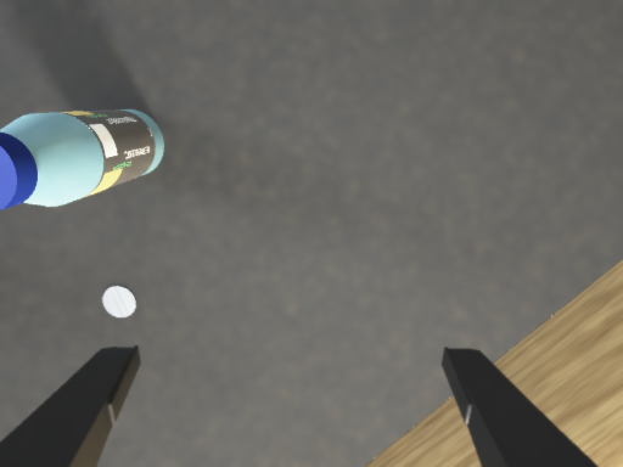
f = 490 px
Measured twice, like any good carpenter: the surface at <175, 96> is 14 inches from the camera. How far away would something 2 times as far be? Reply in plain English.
That would be 28 inches.
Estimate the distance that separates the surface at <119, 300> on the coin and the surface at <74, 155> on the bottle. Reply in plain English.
It comes to 7.1 inches.
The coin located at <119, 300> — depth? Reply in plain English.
That's 15.7 inches.
